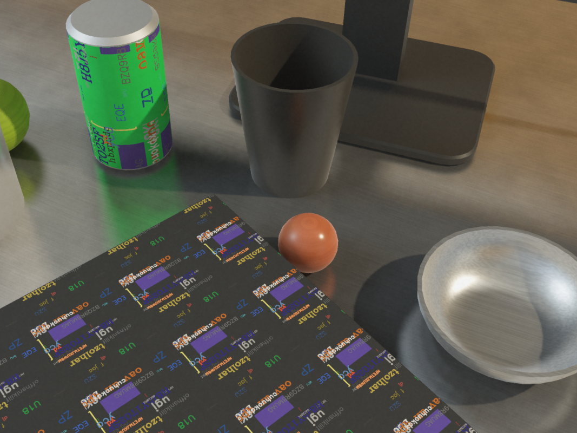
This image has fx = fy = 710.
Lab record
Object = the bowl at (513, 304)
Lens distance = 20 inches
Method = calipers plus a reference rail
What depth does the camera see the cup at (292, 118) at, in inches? 20.1 inches
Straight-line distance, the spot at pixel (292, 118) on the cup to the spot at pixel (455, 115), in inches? 8 inches
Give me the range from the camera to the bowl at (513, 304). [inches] 20 inches
